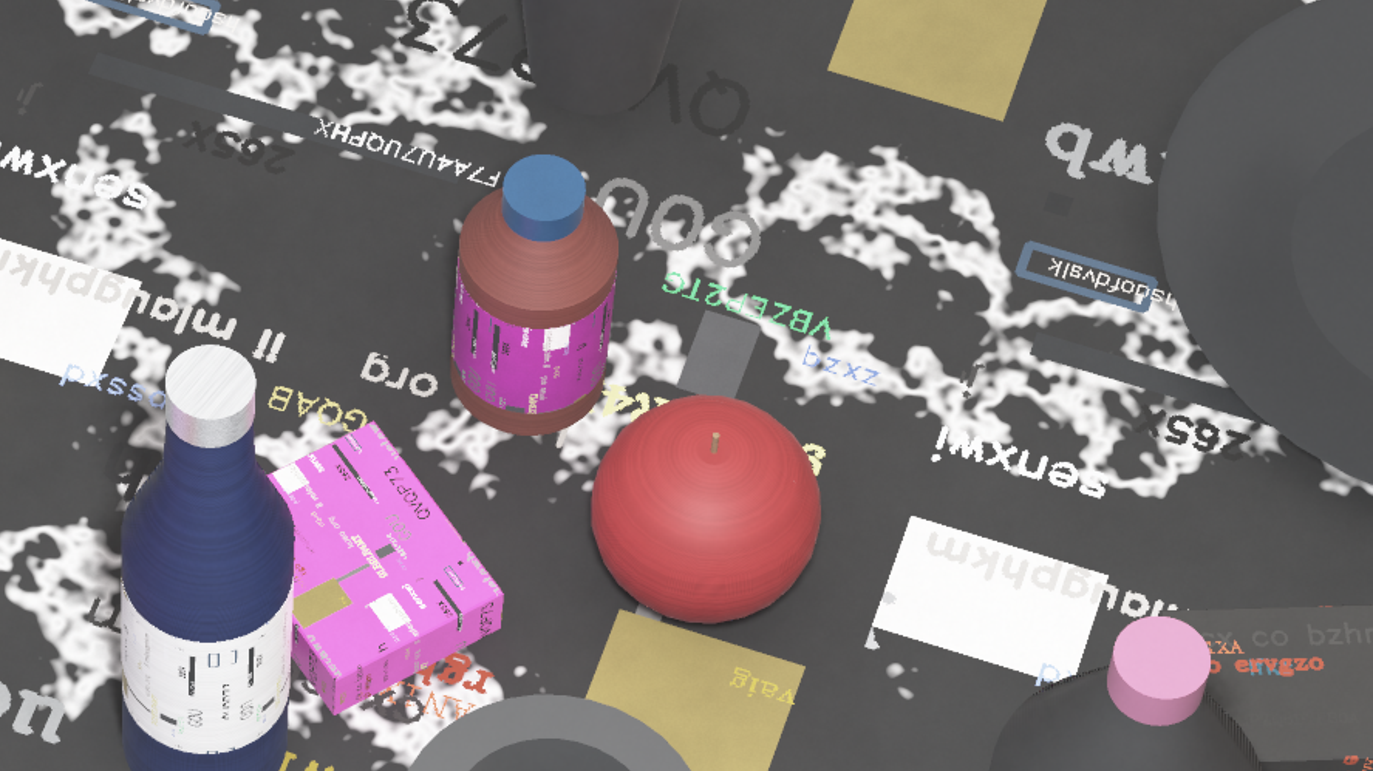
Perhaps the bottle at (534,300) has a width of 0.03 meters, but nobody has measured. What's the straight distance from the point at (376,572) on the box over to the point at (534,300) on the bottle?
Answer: about 0.11 meters
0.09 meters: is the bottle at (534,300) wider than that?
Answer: no
